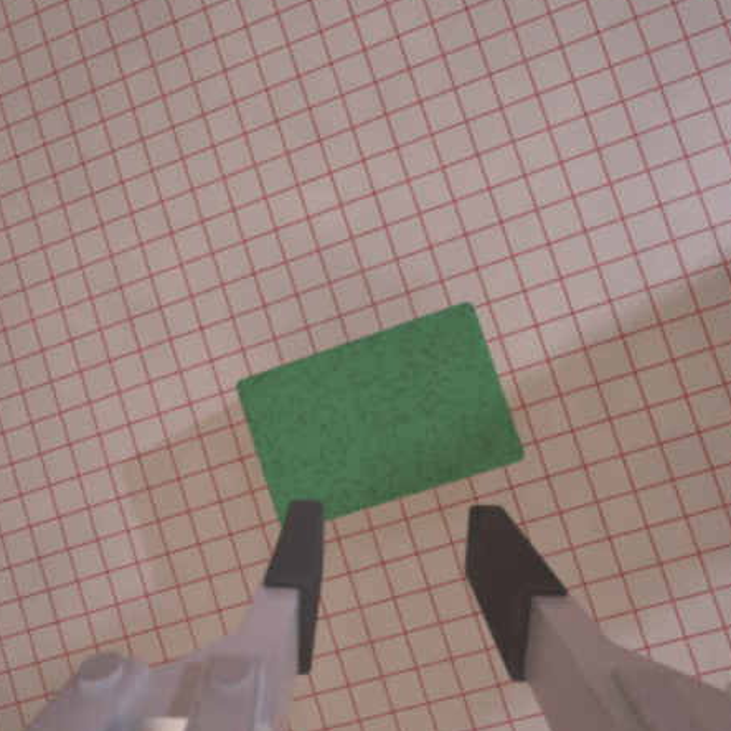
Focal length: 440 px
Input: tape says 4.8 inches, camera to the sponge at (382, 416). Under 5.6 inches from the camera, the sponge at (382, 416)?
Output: yes
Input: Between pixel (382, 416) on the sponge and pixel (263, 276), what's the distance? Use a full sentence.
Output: The direct distance between pixel (382, 416) on the sponge and pixel (263, 276) works out to 2.8 inches.
